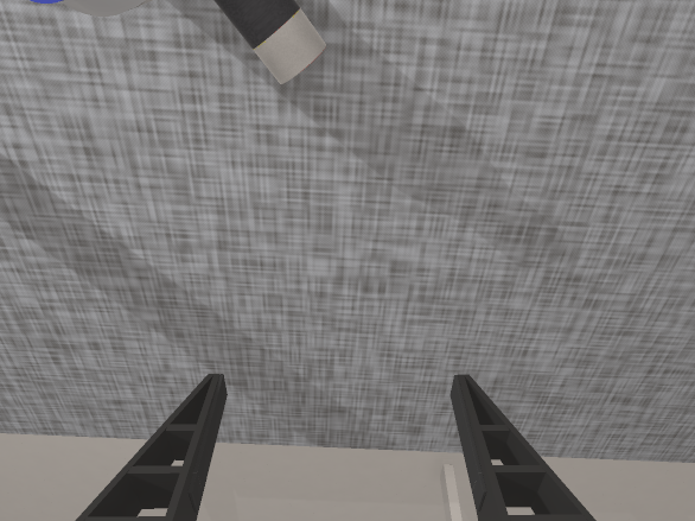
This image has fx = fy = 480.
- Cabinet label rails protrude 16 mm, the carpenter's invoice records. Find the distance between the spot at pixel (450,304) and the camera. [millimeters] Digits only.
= 390
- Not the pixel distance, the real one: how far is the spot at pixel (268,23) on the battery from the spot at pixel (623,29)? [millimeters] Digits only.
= 195
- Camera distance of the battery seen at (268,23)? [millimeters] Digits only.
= 242
